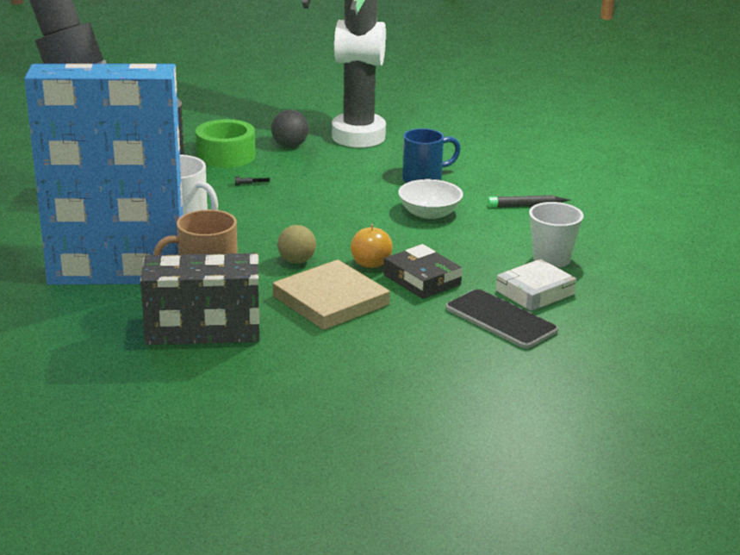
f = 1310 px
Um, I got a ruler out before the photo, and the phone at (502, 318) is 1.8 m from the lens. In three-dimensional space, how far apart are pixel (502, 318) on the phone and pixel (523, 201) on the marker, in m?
0.38
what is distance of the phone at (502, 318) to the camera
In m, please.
1.8
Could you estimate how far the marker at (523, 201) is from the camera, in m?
2.13
